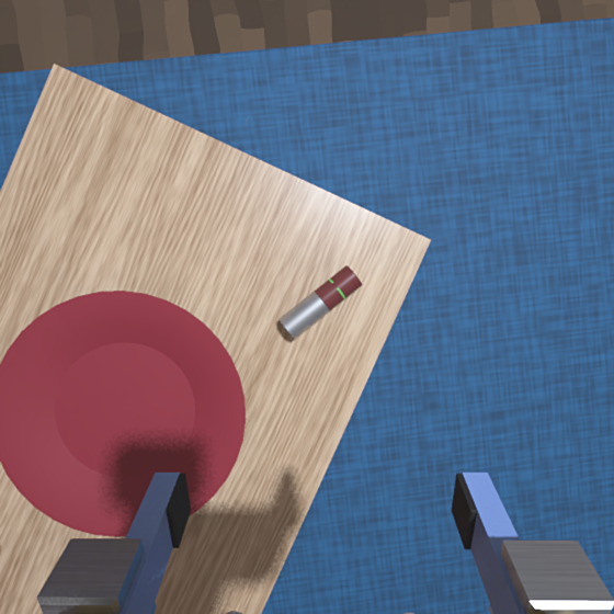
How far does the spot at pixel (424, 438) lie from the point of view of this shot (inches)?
15.4 in.
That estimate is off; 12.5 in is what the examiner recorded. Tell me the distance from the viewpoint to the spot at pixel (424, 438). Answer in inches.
12.5 in.
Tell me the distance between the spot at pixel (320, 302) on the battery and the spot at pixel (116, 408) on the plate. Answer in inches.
6 in.
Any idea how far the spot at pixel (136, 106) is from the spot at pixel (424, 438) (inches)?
11.6 in.
